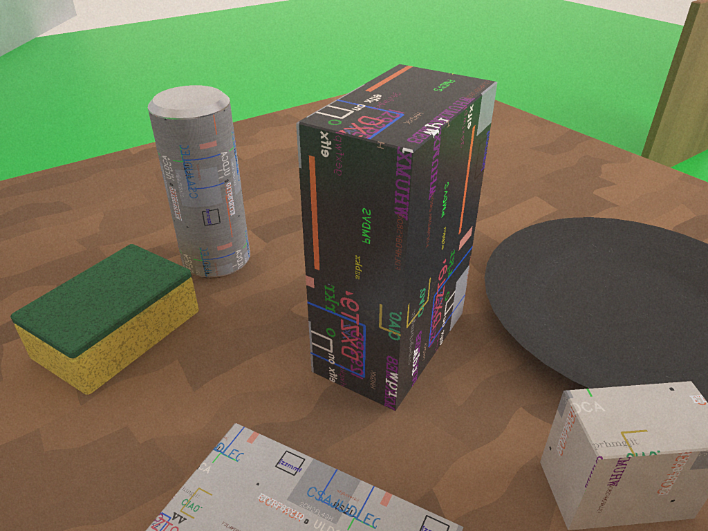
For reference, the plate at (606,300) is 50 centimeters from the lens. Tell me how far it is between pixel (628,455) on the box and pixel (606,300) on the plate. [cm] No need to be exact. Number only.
23
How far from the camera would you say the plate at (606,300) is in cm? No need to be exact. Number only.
50
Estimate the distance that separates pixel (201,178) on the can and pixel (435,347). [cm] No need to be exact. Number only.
24
